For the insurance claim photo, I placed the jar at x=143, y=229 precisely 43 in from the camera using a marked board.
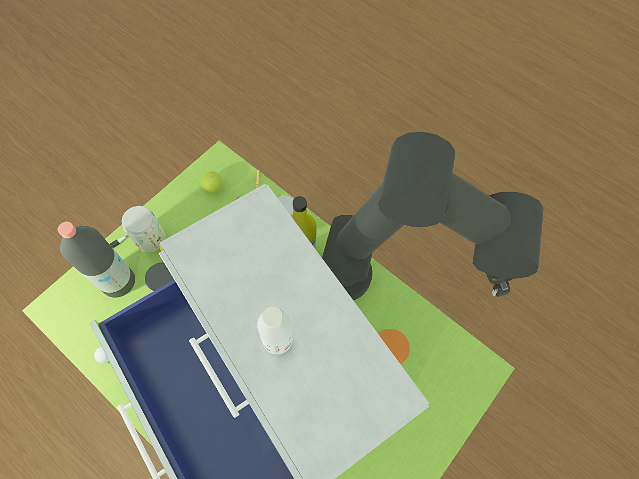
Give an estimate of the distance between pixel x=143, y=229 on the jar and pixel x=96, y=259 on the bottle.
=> 5.7 in
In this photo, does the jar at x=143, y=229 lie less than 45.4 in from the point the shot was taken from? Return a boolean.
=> True
